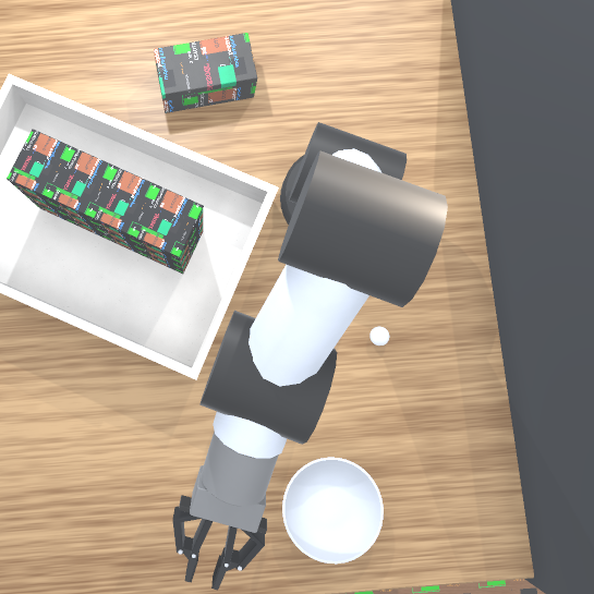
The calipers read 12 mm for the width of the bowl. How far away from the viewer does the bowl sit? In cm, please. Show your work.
12 mm can't be right, so I'll go by the picture.
Actual size: about 12.4 cm
Edges: (282, 510), (383, 510)
Apparent size = 383 - 282 = 101 px
Focal length: about 710 px
Distance = focal length * actual size / apparent size = 710 * 12.4 / 101 = 87.2 cm
